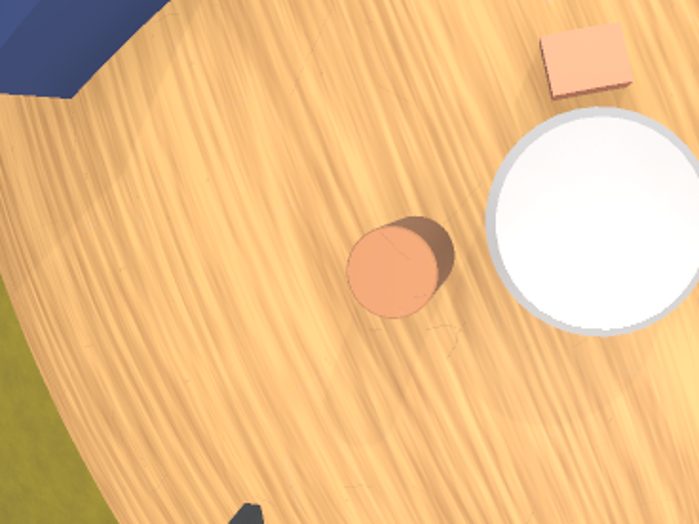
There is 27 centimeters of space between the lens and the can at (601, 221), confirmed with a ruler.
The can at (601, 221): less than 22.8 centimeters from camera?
no
